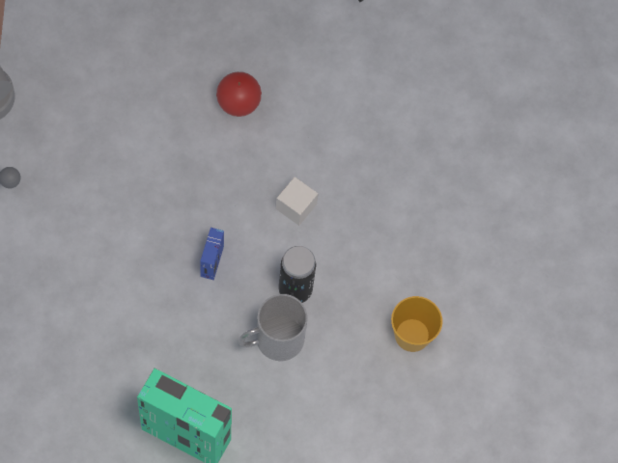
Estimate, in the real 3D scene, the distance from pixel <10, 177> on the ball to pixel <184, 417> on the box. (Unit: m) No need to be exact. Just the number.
0.6
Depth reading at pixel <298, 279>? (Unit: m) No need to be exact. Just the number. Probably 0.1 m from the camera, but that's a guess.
3.1
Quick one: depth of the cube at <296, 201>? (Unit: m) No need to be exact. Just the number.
3.2
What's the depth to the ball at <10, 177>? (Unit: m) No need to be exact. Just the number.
3.2
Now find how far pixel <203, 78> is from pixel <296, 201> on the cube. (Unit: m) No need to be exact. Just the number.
0.3
